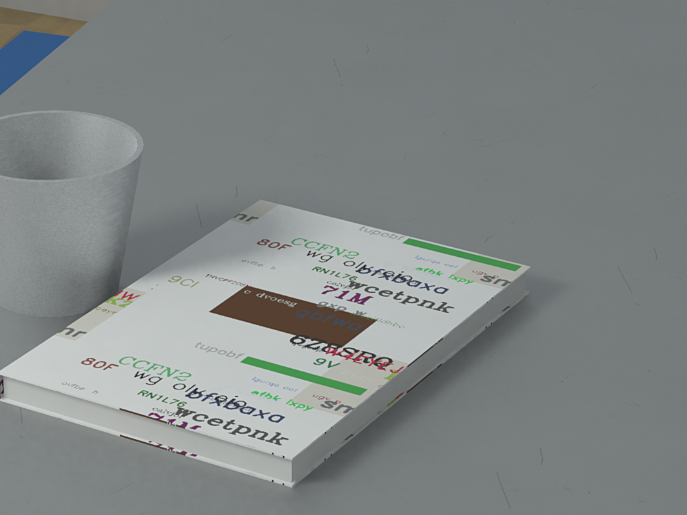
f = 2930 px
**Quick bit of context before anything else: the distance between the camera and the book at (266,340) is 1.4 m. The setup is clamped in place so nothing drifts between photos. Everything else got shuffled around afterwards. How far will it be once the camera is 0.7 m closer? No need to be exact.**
Going by the figure you gave, it's 0.7 m.

